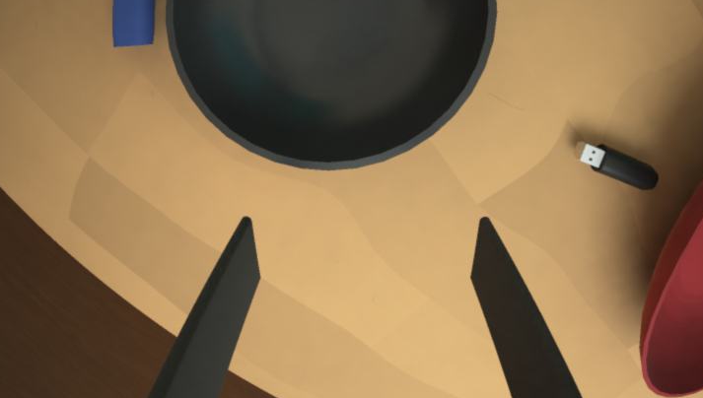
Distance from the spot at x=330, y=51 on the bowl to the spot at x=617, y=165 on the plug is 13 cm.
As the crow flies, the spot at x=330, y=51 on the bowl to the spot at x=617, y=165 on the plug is 13 cm.
